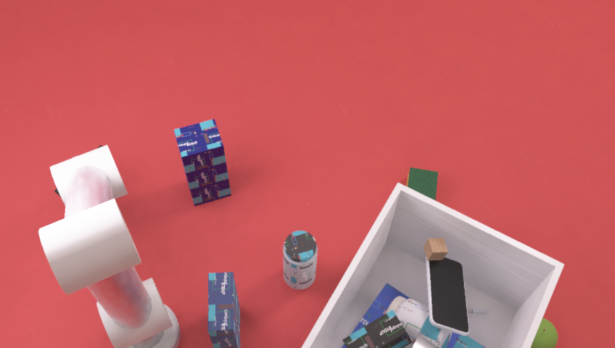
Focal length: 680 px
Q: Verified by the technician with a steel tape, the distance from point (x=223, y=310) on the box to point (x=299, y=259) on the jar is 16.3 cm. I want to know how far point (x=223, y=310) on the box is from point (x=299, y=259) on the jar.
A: 16.3 cm
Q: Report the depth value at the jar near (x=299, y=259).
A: About 118.3 cm
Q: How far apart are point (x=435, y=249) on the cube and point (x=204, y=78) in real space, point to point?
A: About 69.3 cm
